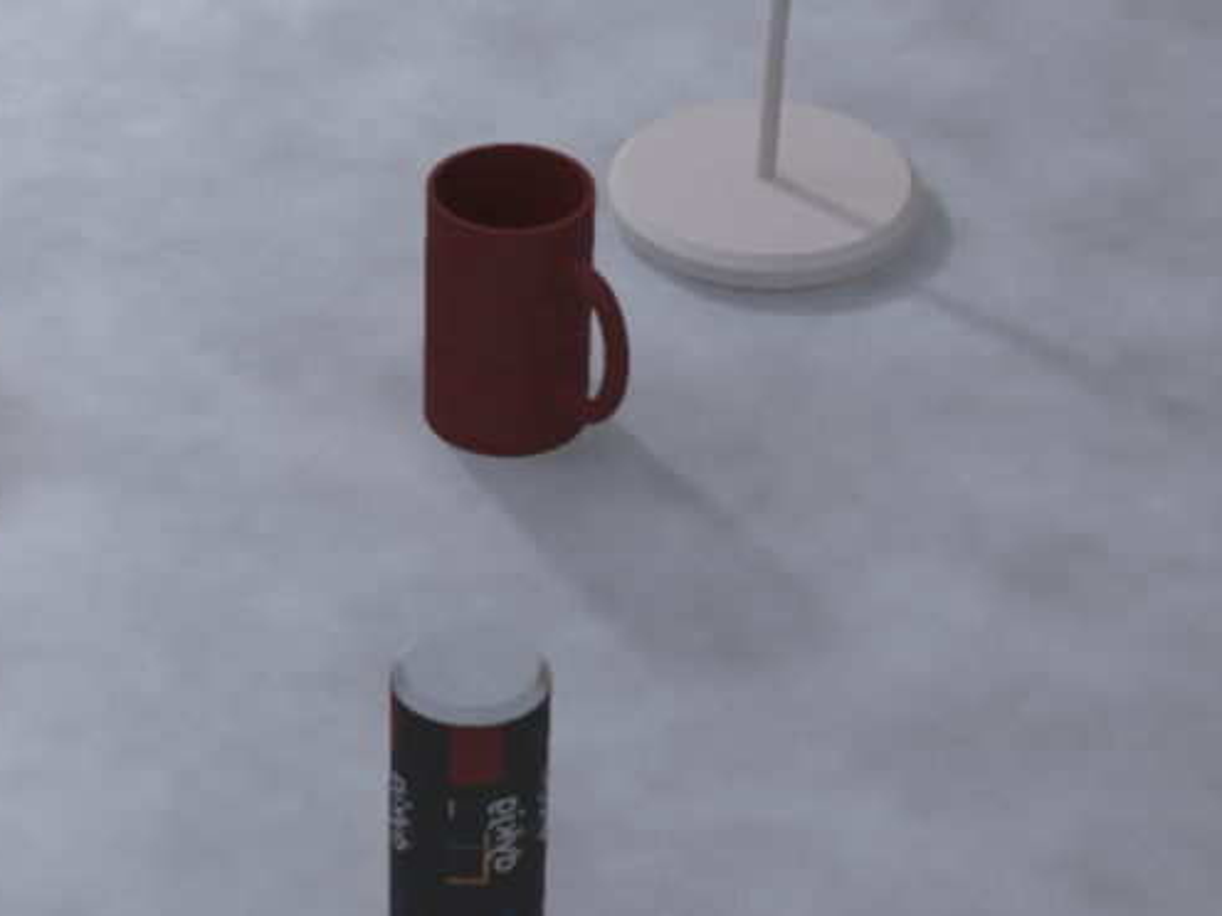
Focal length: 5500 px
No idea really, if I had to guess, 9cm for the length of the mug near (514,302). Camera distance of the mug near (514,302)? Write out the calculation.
Real span ≈ 12.0 cm
Opposite edges: (525, 144), (525, 455)
Span in the image = 455 - 144 = 311 px
Depth = focal length · real span / span in the image = 5500 · 12.0 / 311 = 212.2 cm
